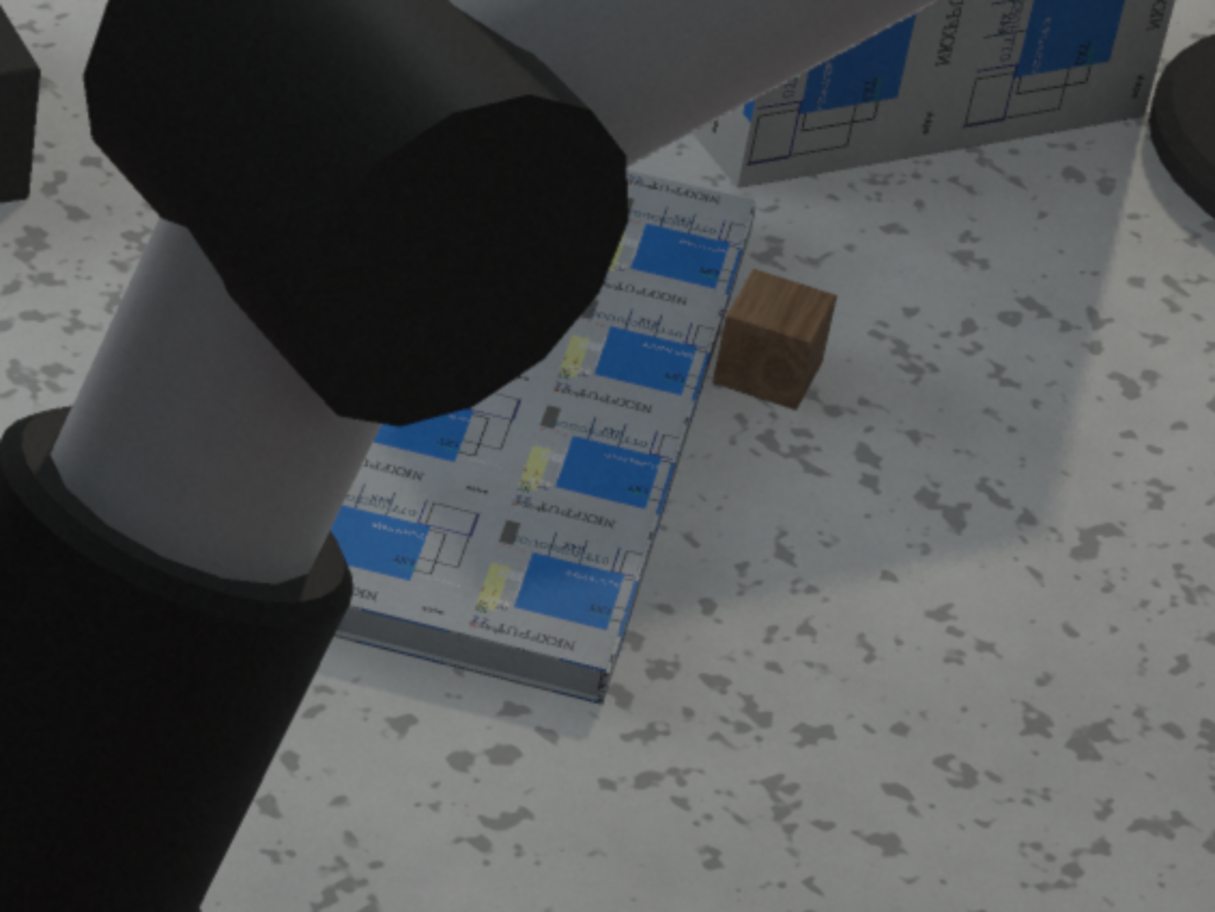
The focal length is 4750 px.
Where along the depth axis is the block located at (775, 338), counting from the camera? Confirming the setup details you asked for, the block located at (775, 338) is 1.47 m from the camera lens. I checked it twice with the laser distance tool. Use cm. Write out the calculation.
Distance from the camera = 147.0 cm, as given
So the depth is 147.0 cm.
